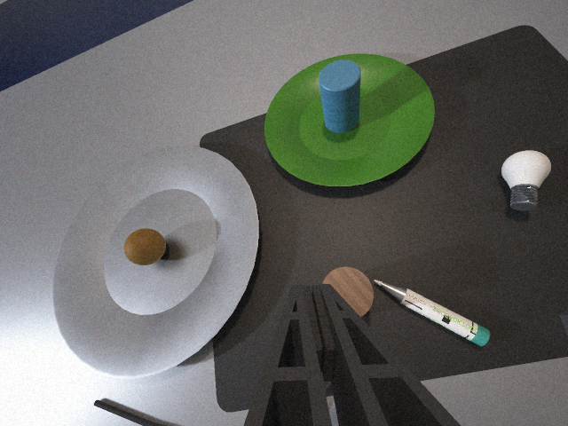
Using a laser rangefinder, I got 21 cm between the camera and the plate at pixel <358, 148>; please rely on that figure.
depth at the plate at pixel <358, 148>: 21 cm
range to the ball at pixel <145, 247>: 19.4 cm
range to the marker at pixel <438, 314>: 14.9 cm
